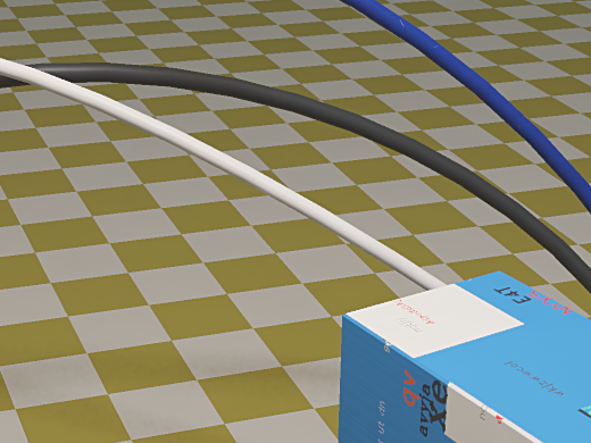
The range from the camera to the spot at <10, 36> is 145.5 centimetres.
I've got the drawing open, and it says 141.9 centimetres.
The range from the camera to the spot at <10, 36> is 141.9 centimetres.
